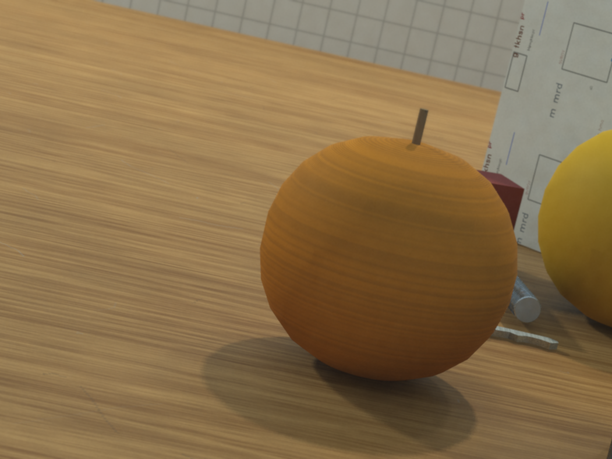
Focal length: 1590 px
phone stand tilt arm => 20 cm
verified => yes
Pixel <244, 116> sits 87 cm from the camera.
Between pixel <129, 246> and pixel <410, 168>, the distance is 14 cm.
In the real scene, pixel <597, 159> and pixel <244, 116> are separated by 34 cm, point to point.
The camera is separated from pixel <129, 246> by 55 cm.
